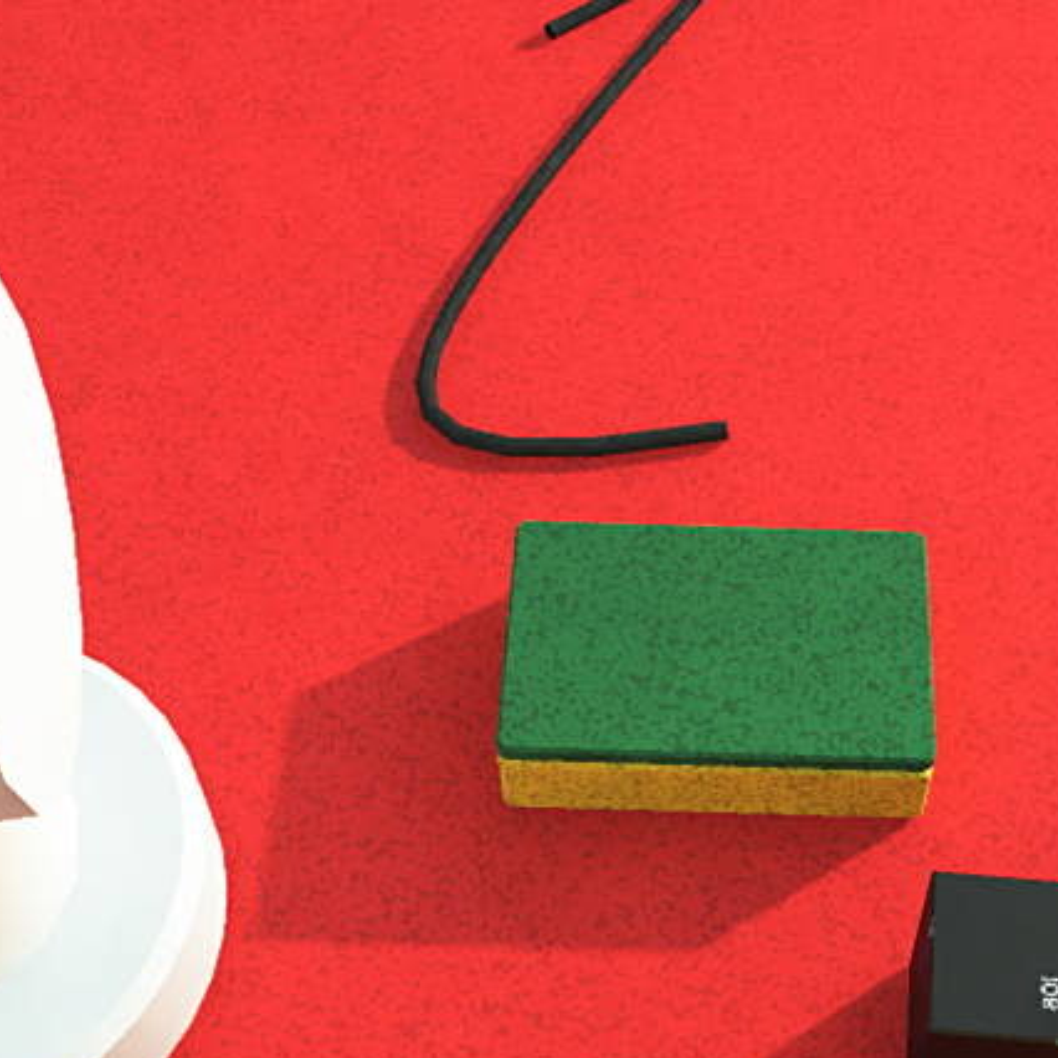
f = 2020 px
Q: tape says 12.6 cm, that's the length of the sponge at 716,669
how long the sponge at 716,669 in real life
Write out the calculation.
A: Real size = 12.6 cm (from the question)
So the length is 12.6 cm.
